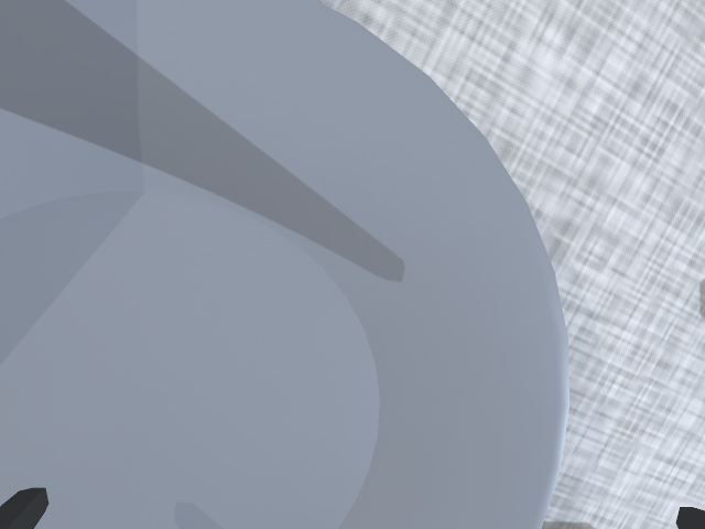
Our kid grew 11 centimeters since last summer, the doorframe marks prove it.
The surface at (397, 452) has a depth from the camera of 13 centimeters.
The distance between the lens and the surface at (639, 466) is 16 centimeters.
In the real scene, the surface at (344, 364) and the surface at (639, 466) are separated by 10 centimeters, point to point.
